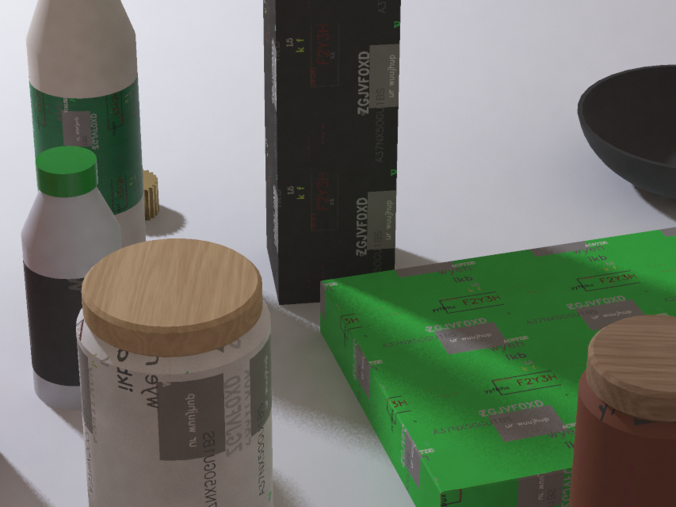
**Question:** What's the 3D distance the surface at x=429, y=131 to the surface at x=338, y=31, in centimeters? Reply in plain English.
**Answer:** ~27.8 cm

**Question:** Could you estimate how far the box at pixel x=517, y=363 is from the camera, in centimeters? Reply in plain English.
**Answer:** That's 100.1 cm.

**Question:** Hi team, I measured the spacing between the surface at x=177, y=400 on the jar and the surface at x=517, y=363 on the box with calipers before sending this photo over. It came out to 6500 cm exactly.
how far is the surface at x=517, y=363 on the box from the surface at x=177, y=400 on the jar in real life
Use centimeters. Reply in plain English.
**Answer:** It looks closer to 23.6 cm, so I'd double-check that 6500 cm.

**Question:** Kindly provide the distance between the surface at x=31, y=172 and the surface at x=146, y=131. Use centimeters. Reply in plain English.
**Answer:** Estimated: 8.9 cm.

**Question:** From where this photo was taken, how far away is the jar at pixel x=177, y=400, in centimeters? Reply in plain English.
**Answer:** 82.5 cm.

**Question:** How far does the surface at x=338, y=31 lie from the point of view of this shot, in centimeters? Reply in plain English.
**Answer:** 103 cm or so.

